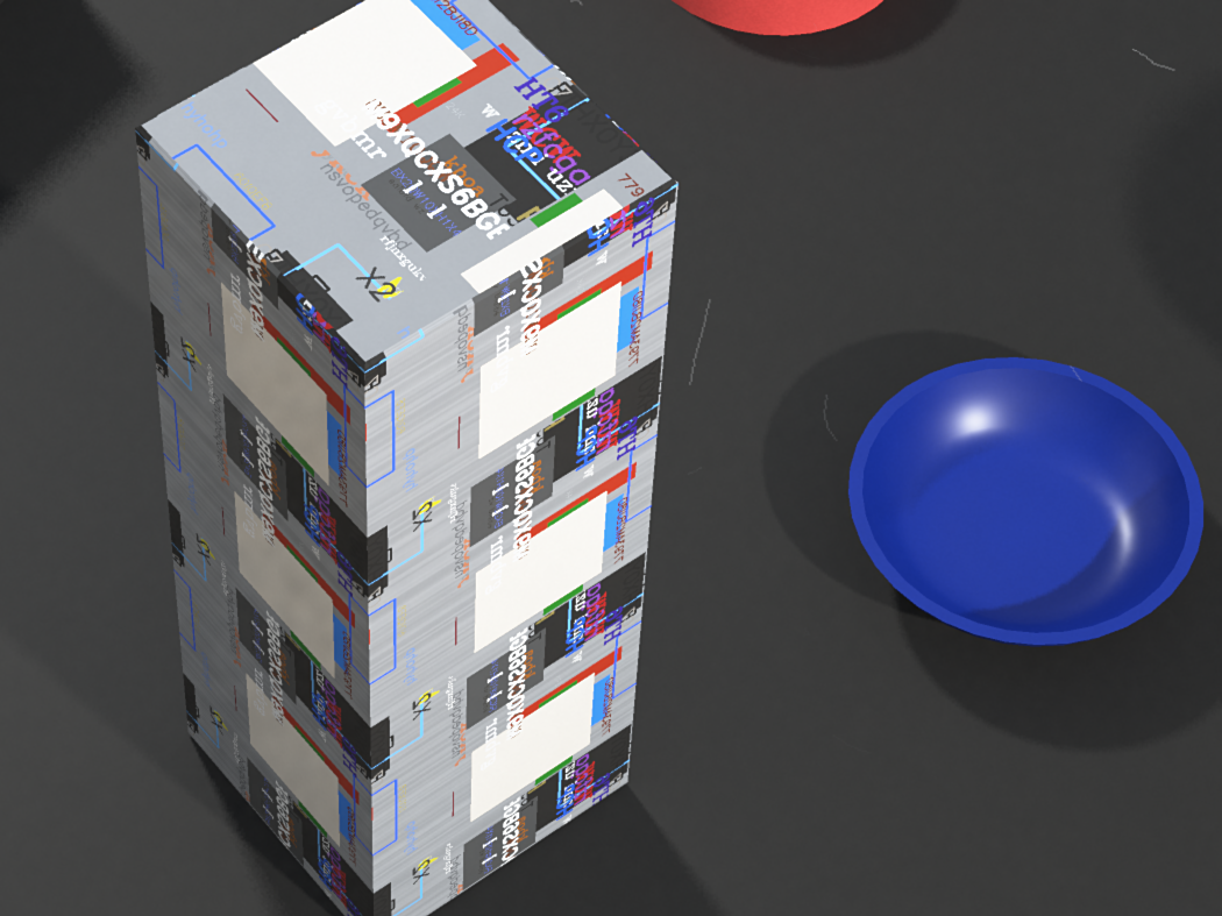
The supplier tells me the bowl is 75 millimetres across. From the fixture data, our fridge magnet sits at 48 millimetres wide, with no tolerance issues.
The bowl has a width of 75 millimetres.
